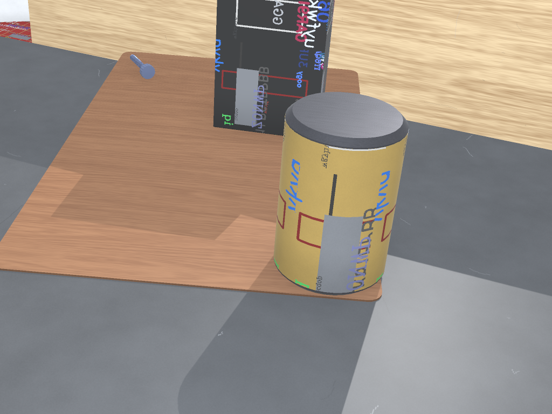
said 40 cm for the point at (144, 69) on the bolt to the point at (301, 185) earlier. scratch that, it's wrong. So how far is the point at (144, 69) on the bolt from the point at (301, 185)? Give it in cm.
~36.3 cm

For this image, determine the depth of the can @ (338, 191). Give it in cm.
~44.4 cm

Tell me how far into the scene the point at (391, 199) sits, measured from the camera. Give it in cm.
~46.4 cm

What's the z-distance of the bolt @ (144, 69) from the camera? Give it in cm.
~76.3 cm

